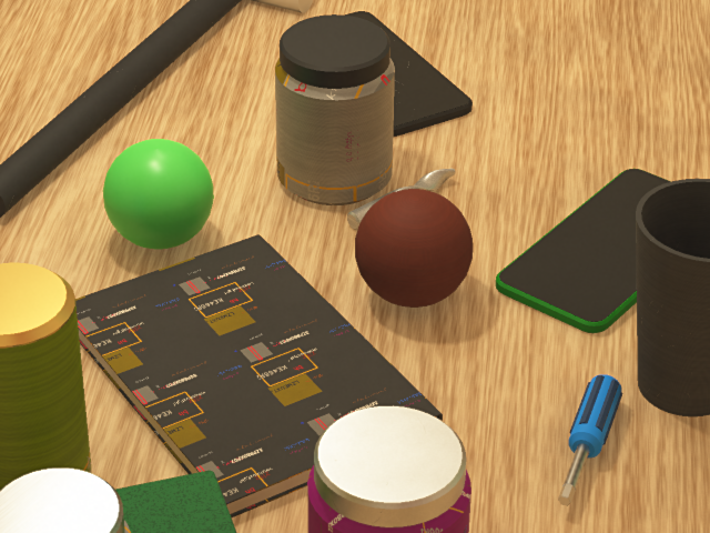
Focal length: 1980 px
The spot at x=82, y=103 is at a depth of 129 centimetres.
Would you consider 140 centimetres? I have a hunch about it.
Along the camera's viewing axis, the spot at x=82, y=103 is 129 centimetres out.
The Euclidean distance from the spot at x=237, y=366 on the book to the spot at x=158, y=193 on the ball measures 13 centimetres.
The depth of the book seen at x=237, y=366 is 110 centimetres.
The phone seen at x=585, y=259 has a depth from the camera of 119 centimetres.
